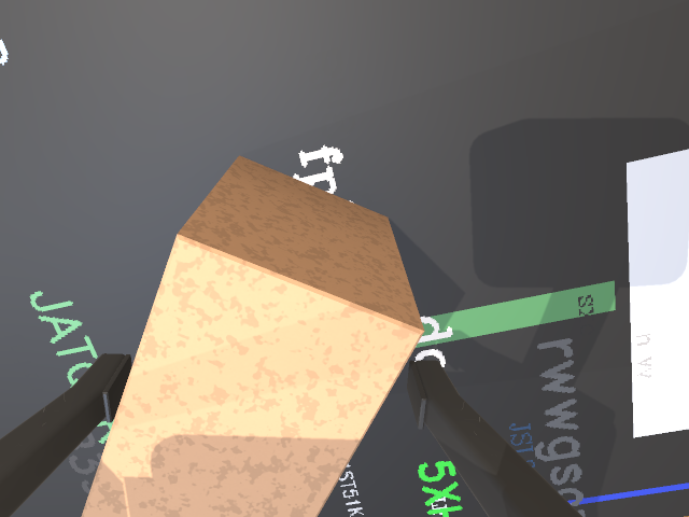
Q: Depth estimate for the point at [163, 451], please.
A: ~0.139 m
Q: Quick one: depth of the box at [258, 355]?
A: ~0.128 m
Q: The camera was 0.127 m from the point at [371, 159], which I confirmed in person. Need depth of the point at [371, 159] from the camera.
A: 0.127 m
